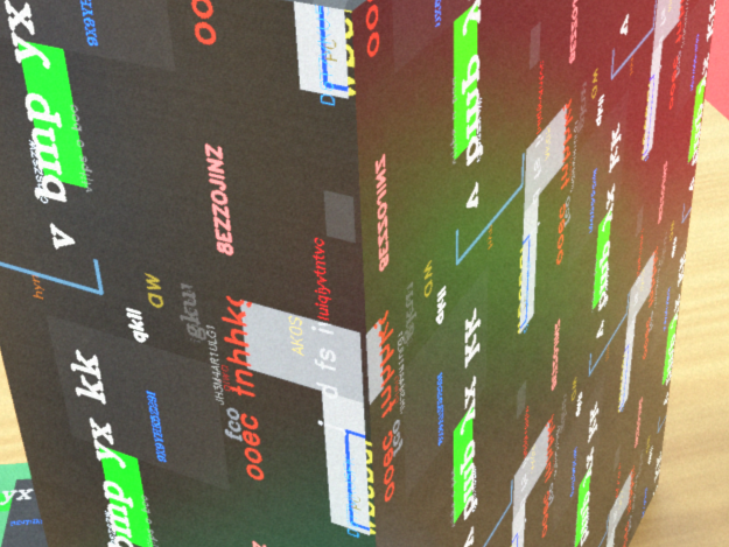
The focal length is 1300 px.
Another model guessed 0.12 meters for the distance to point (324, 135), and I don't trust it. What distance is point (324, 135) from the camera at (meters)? ~0.144 meters
